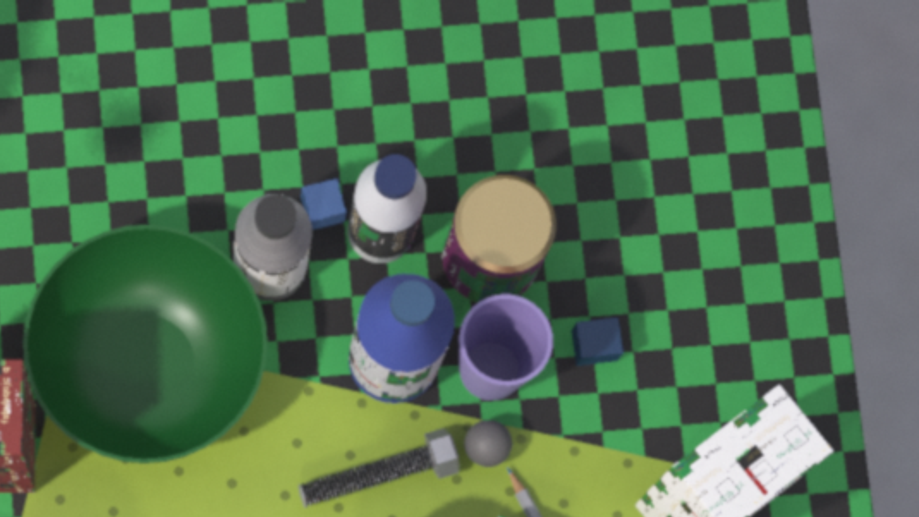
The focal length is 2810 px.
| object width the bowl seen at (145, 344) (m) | 0.18 |
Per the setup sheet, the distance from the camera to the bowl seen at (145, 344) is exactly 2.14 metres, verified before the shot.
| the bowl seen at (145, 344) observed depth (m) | 2.14 |
